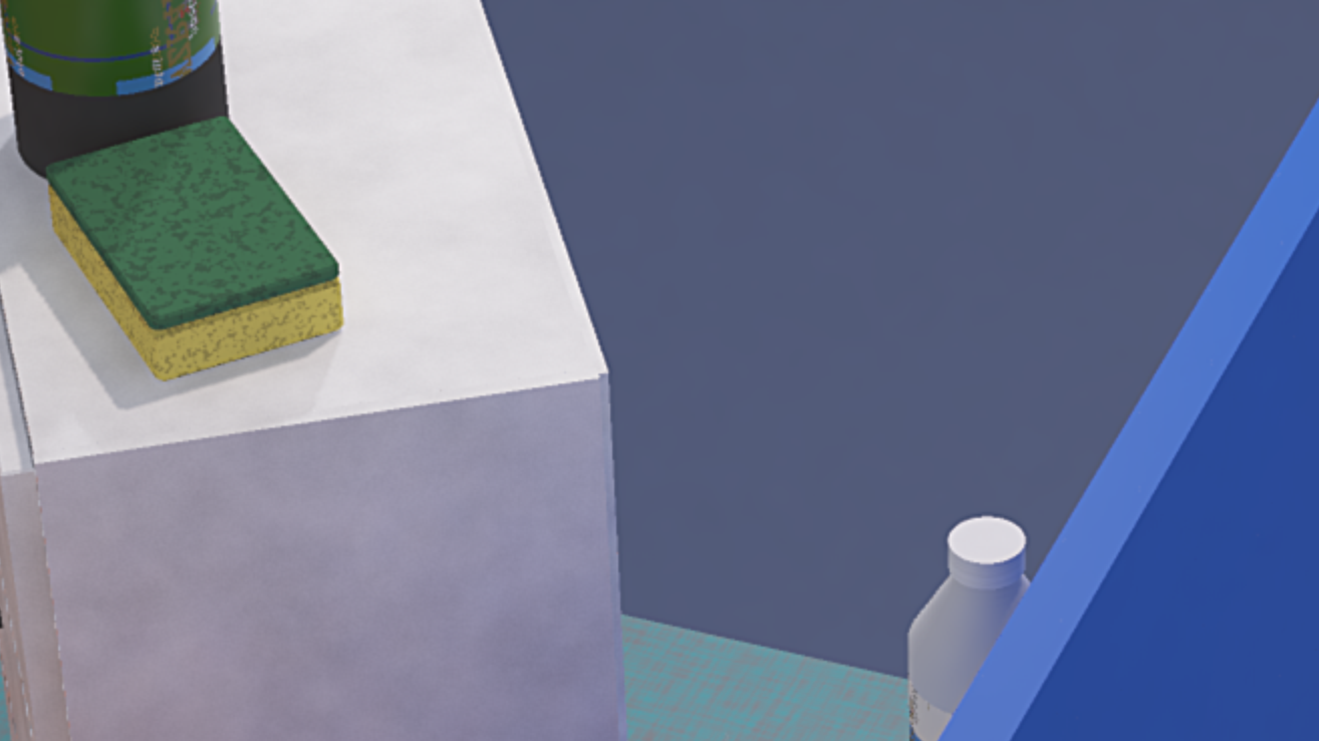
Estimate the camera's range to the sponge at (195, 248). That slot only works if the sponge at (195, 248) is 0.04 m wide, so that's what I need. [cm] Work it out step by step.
Real span ≈ 7.6 cm
Endpoints: (87, 279), (302, 215)
Apparent span = √((302 - 87)² + (279 - 215)²) = 224 px
Focal length ≈ 5780 px
Distance = focal length · real span / apparent span = 5780 · 7.6 / 224 = 196.1 cm
